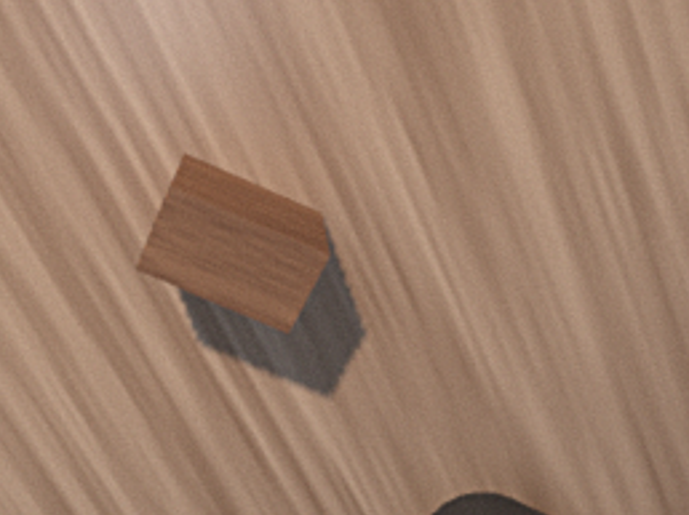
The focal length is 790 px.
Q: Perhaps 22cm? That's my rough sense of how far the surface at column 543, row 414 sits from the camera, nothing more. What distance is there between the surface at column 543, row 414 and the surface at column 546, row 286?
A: Around 4.3cm.
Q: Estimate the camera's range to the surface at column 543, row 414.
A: Around 25.4cm.
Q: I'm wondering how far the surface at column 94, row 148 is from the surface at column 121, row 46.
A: Around 2.9cm.
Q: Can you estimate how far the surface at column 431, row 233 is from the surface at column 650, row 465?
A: Around 10.5cm.
